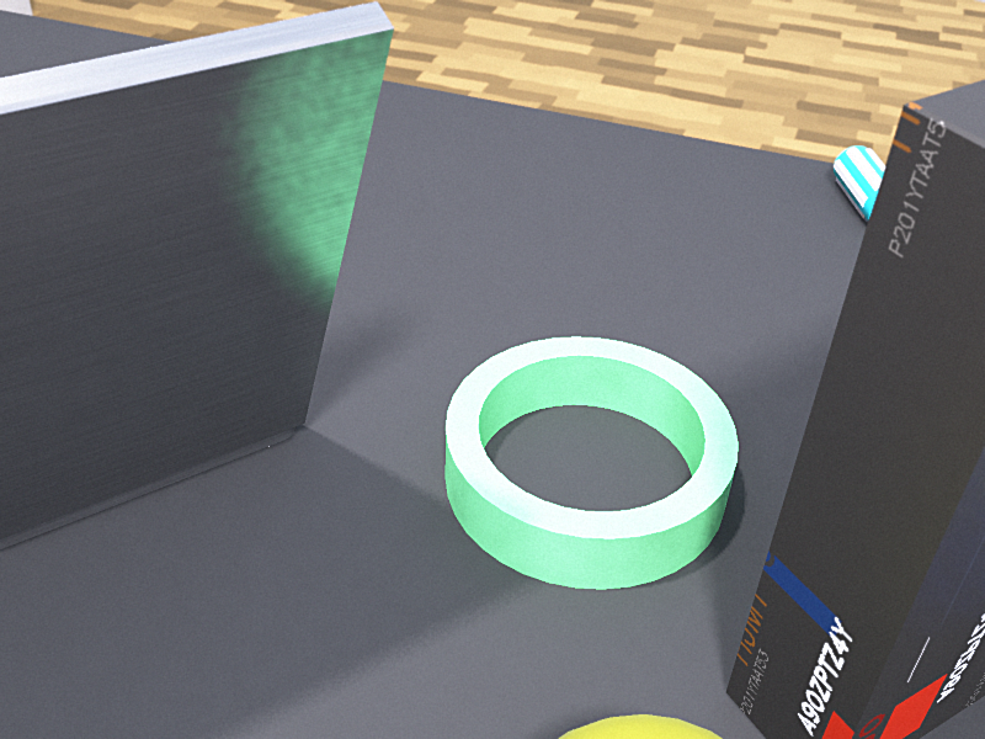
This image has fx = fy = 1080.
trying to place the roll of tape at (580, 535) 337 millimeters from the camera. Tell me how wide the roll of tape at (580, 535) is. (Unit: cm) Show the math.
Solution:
Depth: about 35.2 cm
Endpoints: (446, 463), (735, 463)
Apparent size = 735 - 446 = 289 px
Physical size = depth * apparent size / focal length = 35.2 * 289 / 1080 = 9.4 cm
